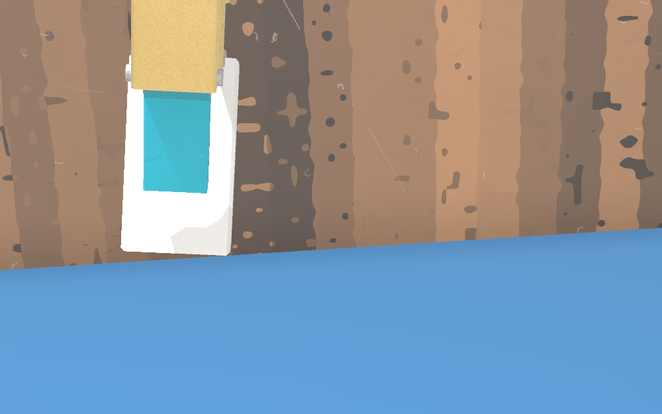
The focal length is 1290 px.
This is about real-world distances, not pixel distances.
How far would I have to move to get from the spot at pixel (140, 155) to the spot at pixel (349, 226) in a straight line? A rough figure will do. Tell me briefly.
approx 51 centimeters
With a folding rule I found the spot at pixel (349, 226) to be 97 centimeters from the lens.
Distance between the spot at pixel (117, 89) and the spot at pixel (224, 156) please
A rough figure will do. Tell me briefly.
52 centimeters
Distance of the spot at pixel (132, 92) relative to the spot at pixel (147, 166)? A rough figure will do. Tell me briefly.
Straight line: 3 centimeters.
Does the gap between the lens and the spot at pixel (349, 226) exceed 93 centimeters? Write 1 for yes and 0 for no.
1
